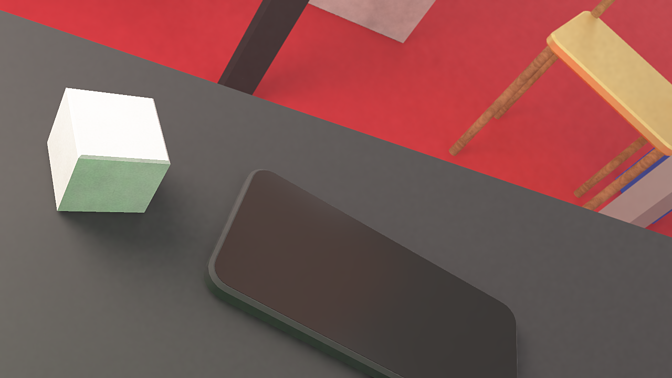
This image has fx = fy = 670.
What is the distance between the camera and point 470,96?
~2.309 meters
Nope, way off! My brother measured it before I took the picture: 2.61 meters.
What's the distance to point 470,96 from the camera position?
2.61 meters
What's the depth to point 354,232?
~0.347 meters
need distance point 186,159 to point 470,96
~2.382 meters
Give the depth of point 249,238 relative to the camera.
~0.309 meters
